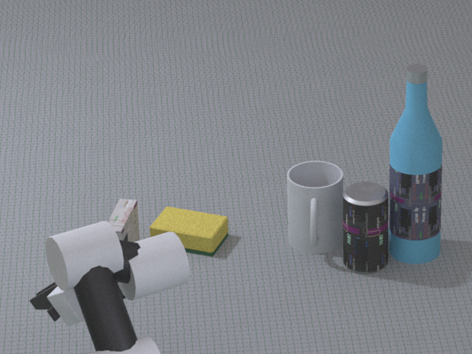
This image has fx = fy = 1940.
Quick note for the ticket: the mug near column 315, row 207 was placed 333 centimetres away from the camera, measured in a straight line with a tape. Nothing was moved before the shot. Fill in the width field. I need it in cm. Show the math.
Distance ≈ 333.0 cm (as stated)
Edge pixels: (287, 207), (342, 207)
Apparent size = 342 - 287 = 55 px
Actual size = distance * apparent size / focal length = 333.0 * 55 / 1940 = 9.4 cm
